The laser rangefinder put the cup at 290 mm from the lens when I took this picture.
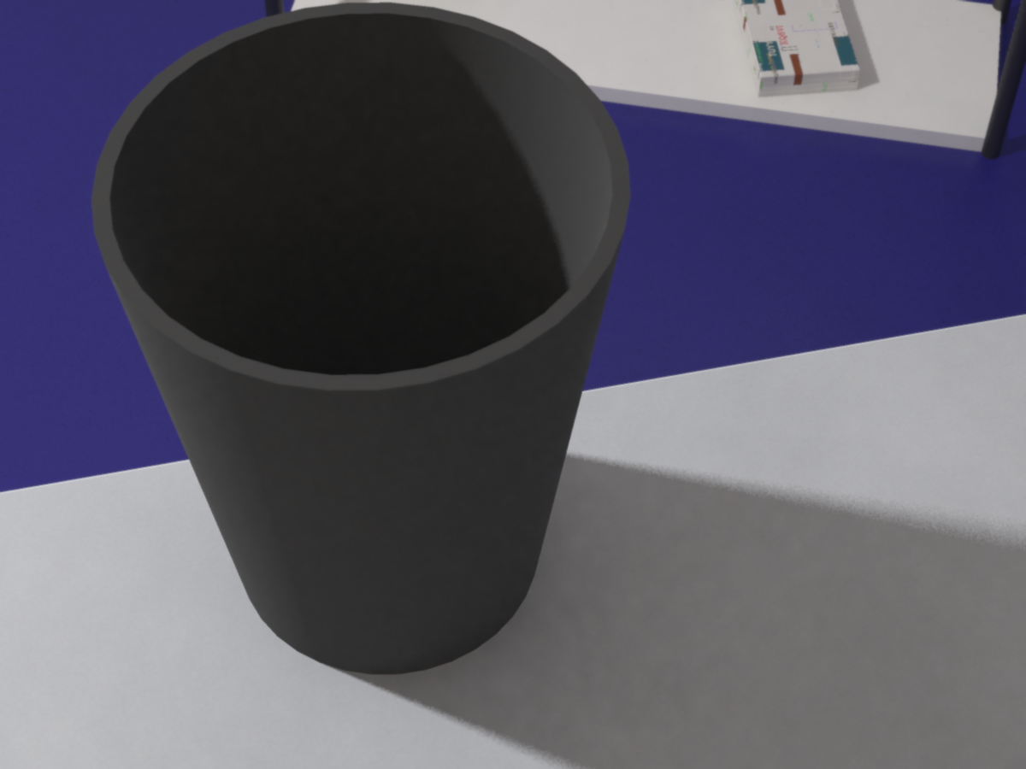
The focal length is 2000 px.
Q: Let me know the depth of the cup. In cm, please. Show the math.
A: Depth = 29.0 cm (your figure)
There's nothing to calculate: the depth is 29.0 cm.
